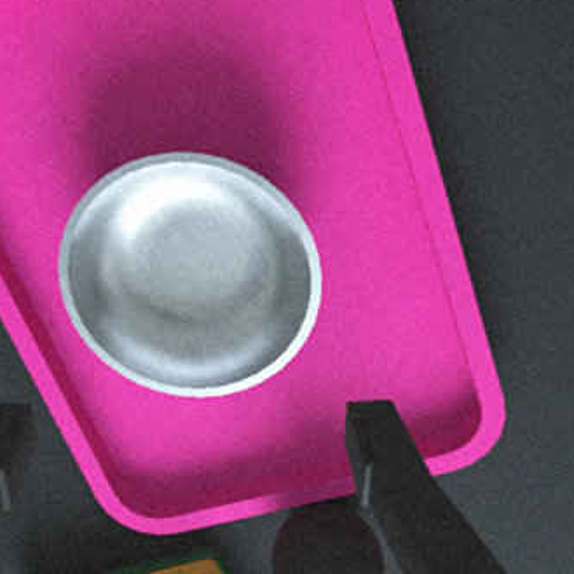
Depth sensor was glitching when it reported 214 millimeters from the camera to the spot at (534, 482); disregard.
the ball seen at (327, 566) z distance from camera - 239 millimeters.
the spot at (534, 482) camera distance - 268 millimeters.
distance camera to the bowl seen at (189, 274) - 227 millimeters.
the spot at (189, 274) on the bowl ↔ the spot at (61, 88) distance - 76 millimeters.
